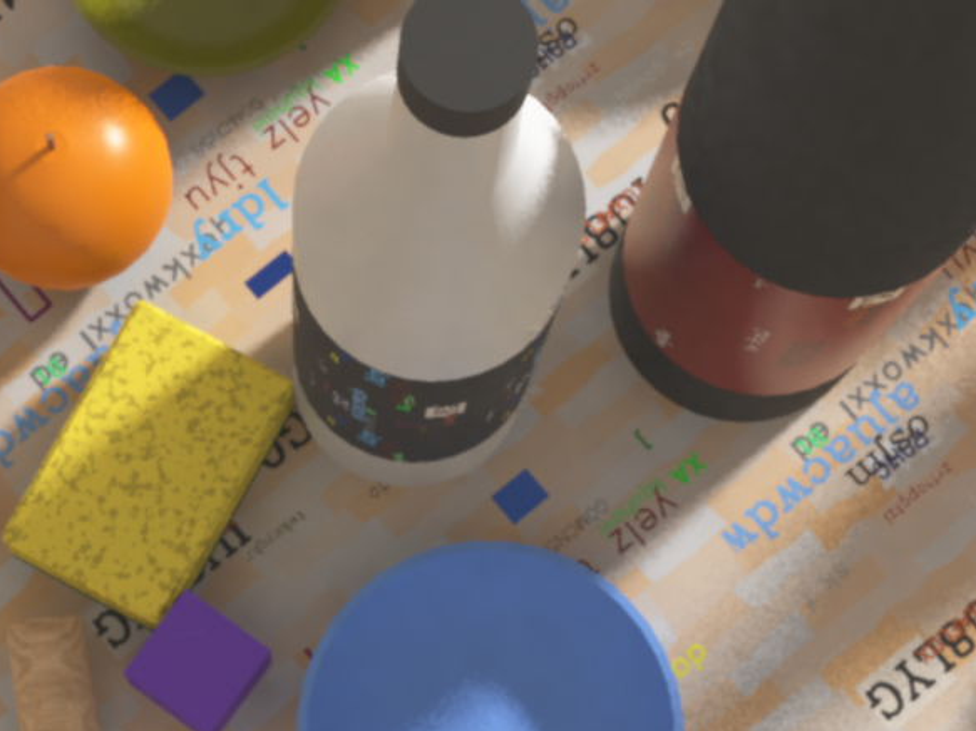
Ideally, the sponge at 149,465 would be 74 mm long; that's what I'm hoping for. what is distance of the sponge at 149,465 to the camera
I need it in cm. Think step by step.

Physical span: about 9.1 cm
Opposite edges: (80, 591), (220, 342)
Span in the image = sqrt((220 - 80)^2 + (591 - 342)^2) = 286 px
Focal length: about 2570 px
Depth = focal length * physical span / span in the image = 2570 * 9.1 / 286 = 81.8 cm
